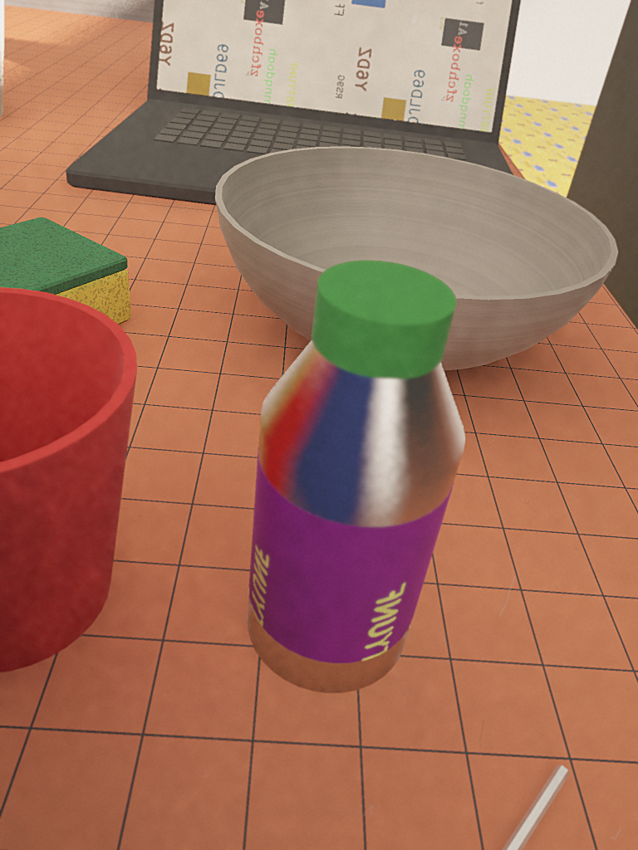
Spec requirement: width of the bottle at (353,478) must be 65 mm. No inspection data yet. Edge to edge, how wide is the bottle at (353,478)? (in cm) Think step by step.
Distance ≈ 16.5 cm
Edge pixels: (257, 469), (453, 484)
Span in pixels = √((453 − 257)² + (484 − 469)²) = 197 px
Focal length ≈ 680 px
Actual span = distance × span in pixels / focal length = 16.5 × 197 / 680 = 4.8 cm
